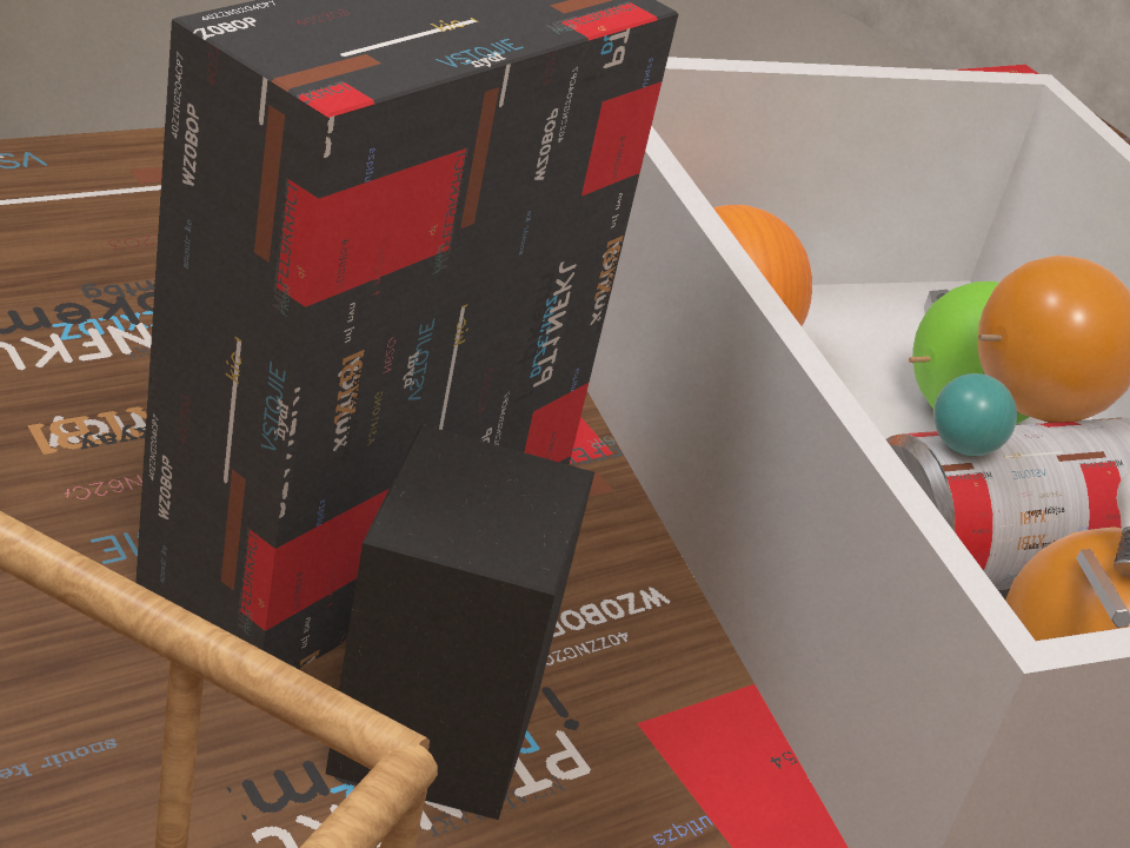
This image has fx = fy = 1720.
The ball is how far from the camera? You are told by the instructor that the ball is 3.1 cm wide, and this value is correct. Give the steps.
Real size ≈ 3.1 cm (as stated)
Edge pixels: (934, 414), (1016, 414)
Size in the image = 1016 − 934 = 82 px
Distance from the camera = focal length × real size / size in the image = 1720 × 3.1 / 82 = 65.0 cm
